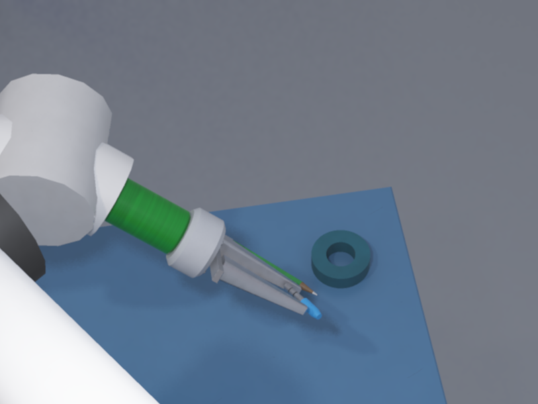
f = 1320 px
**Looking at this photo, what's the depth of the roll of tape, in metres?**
about 1.43 m

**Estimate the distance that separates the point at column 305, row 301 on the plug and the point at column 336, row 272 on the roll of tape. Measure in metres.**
about 0.15 m

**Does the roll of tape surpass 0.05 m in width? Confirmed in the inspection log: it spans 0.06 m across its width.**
yes

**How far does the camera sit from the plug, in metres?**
about 1.21 m

